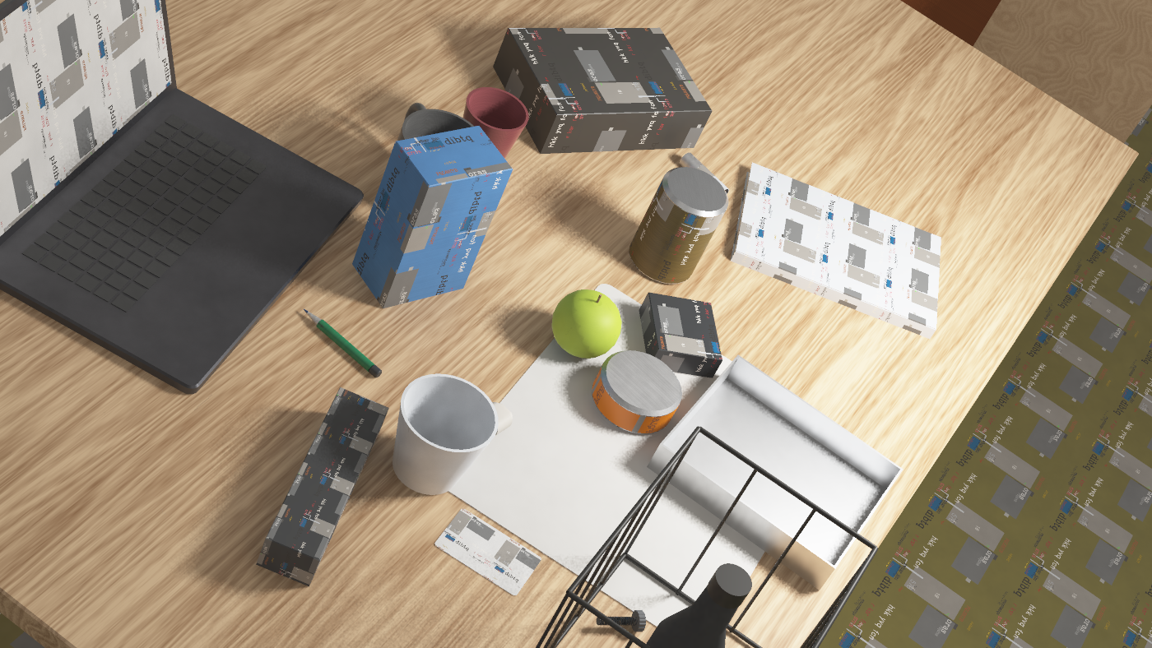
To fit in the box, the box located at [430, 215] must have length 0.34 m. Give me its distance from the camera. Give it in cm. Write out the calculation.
Real size ≈ 18.6 cm
Opposite edges: (401, 304), (463, 128)
Size in the image = √((463 − 401)² + (304 − 128)²) = 187 px
Focal length ≈ 1840 px
Distance from the camera = focal length × real size / size in the image = 1840 × 18.6 / 187 = 183.0 cm
